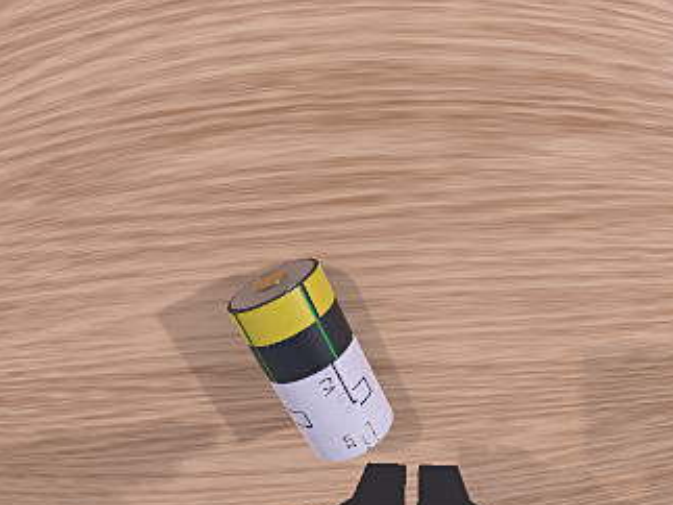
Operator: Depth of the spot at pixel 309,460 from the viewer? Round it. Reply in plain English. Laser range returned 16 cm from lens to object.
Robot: The spot at pixel 309,460 is at a depth of 16 cm.
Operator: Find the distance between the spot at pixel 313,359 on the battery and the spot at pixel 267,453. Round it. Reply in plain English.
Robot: The Euclidean distance from the spot at pixel 313,359 on the battery to the spot at pixel 267,453 measures 6 cm.
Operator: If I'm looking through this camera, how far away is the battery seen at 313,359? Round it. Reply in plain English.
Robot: Measured from the camera, the battery seen at 313,359 is 12 cm away.
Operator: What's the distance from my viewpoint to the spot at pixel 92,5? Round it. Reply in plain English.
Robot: The camera is separated from the spot at pixel 92,5 by 12 cm.
